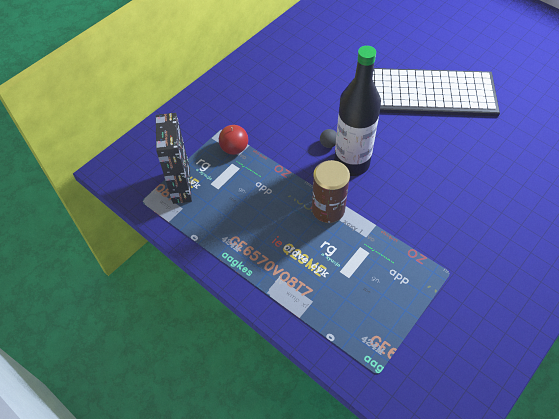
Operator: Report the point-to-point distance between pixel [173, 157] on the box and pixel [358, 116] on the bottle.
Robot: ~34.3 cm
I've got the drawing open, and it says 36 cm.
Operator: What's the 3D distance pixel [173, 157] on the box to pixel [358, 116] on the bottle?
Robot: 36 cm
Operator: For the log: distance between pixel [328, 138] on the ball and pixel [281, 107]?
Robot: ~16.9 cm
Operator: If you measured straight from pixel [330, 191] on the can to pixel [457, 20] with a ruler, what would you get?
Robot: ~74.2 cm
